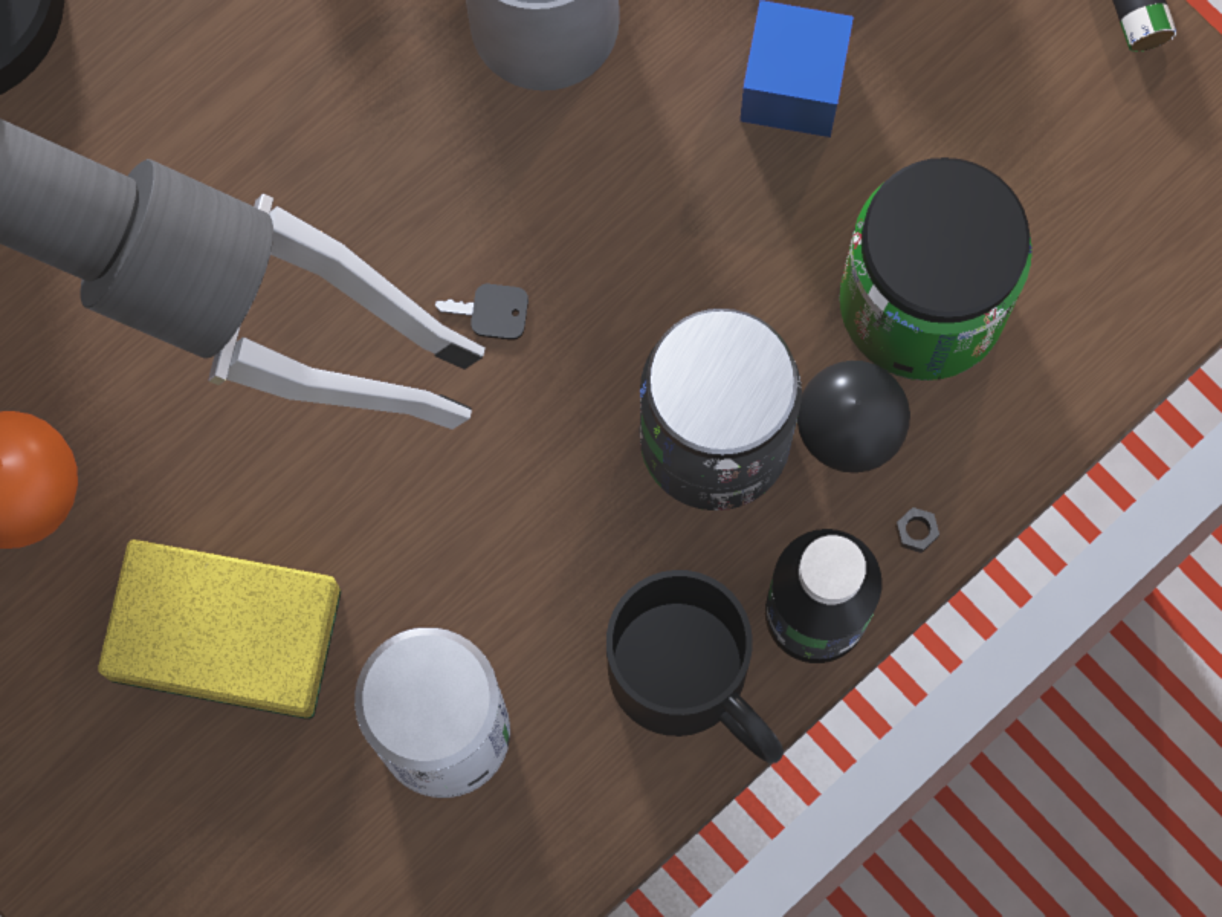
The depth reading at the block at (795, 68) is 1.36 m.
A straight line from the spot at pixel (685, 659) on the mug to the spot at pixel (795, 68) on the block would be 0.31 m long.
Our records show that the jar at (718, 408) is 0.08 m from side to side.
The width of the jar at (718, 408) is 0.08 m.
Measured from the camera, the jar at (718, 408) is 1.32 m away.
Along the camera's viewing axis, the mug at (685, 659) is 1.41 m out.
